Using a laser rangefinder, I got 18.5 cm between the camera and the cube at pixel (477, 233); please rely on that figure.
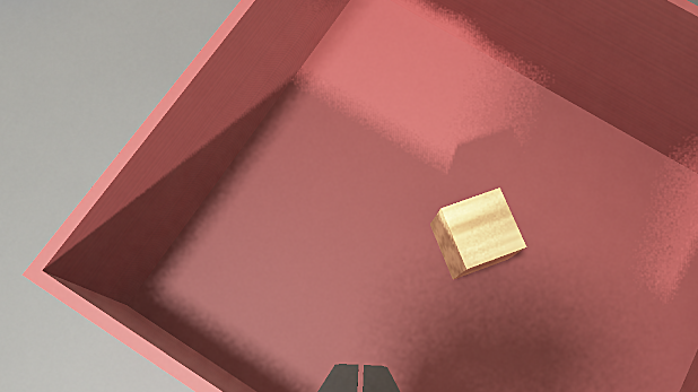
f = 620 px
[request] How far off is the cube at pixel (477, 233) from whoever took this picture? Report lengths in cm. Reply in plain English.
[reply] According to the information above, 18.5 cm.
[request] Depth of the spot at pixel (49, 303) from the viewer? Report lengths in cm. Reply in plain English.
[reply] 19.5 cm from the camera.
